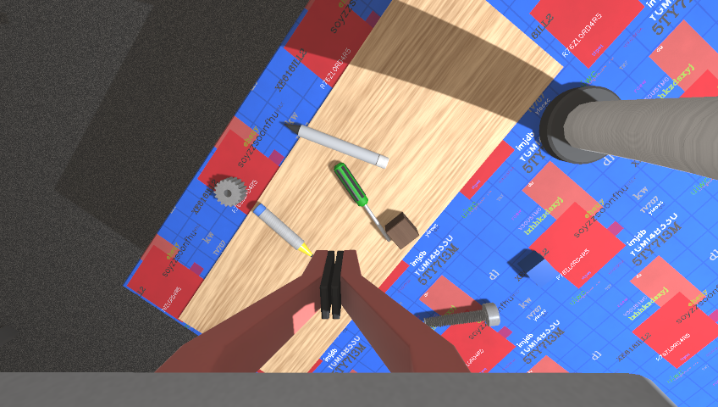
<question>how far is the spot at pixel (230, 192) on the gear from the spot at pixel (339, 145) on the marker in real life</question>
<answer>~6.4 inches</answer>
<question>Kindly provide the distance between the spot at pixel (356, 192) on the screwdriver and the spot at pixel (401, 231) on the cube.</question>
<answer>~3 inches</answer>
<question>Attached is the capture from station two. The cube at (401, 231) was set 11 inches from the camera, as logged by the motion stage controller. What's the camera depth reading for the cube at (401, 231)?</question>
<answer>11 inches</answer>
